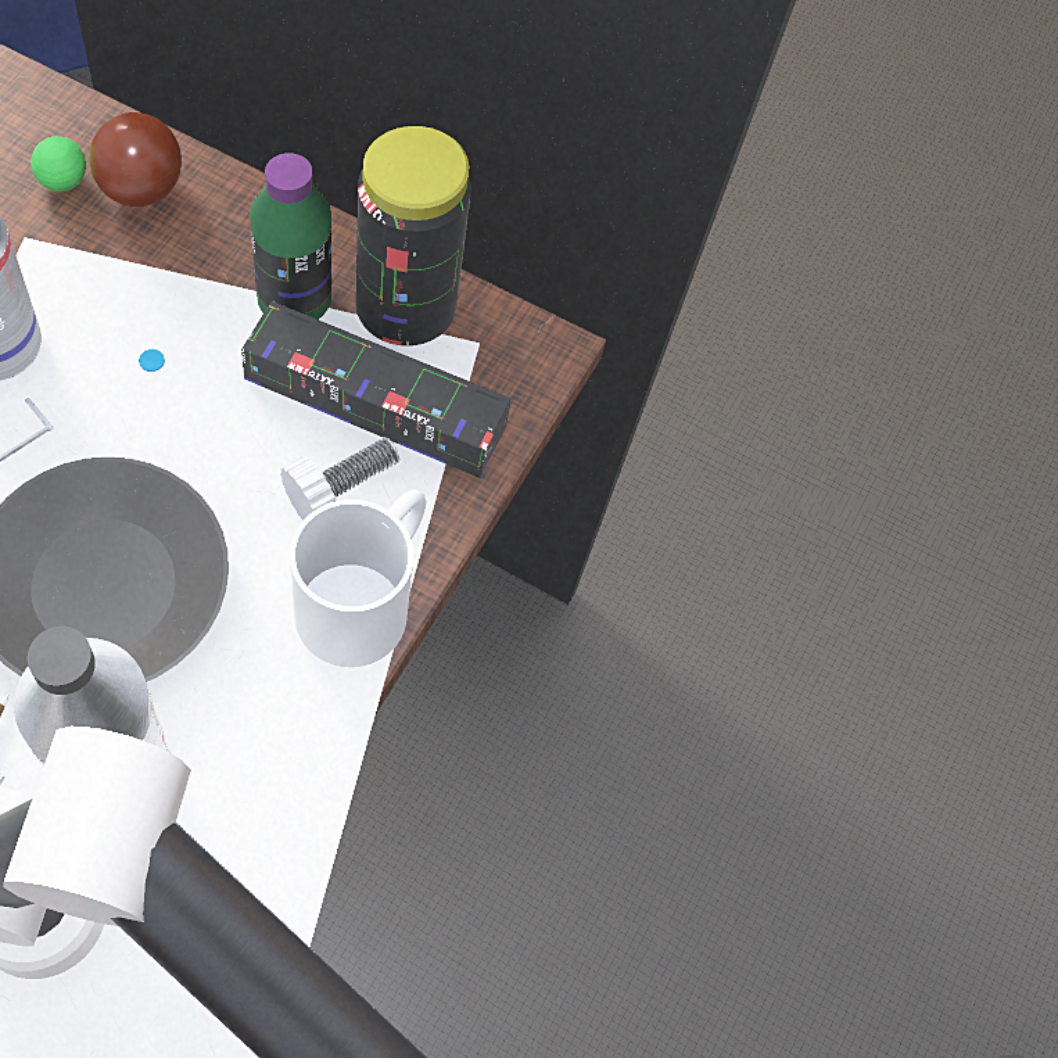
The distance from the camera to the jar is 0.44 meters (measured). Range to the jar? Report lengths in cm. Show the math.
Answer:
Depth = 44.0 cm (given)
No estimate is needed, so the answer is 44.0 cm.
